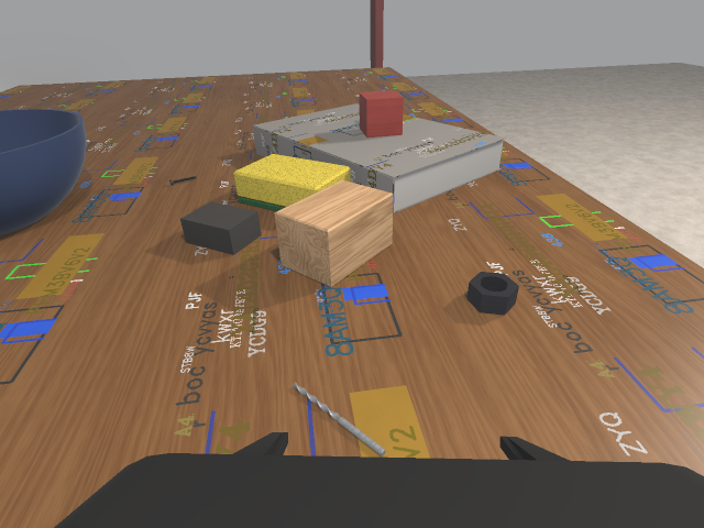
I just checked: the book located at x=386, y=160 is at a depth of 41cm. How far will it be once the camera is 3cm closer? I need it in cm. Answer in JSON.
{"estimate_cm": 38}
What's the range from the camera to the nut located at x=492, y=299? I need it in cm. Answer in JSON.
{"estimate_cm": 26.2}
